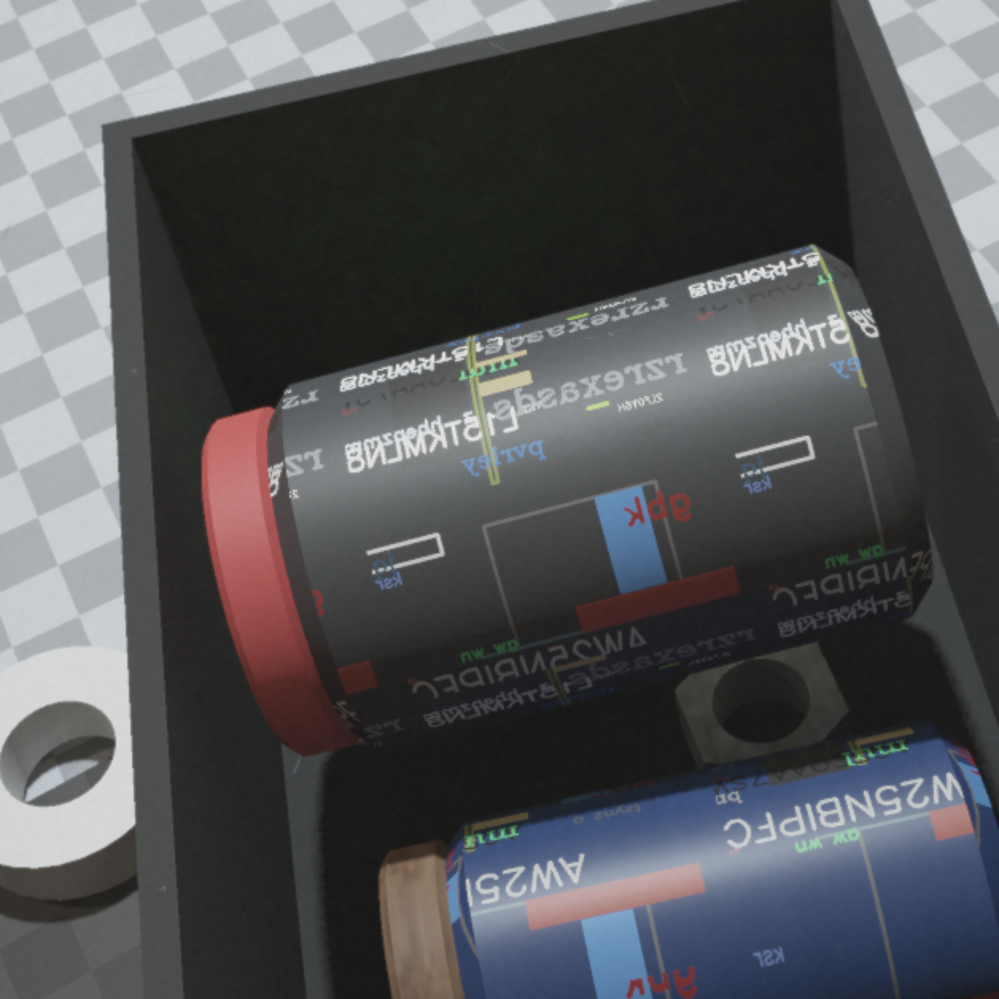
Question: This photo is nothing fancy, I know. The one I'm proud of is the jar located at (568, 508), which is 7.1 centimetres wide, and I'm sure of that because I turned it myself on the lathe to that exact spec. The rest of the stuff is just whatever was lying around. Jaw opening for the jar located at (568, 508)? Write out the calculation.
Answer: True size: about 7.1 cm (your figure)
No estimate is needed, so the answer is 7.1 cm.
